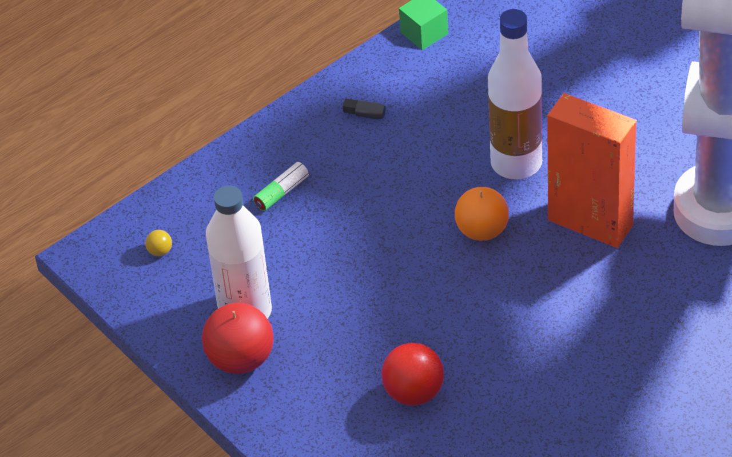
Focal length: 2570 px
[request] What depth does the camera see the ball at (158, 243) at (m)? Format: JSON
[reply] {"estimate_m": 2.89}
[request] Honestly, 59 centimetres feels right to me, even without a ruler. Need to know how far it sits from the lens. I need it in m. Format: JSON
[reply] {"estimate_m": 2.89}
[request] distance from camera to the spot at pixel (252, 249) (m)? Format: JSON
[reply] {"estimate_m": 2.74}
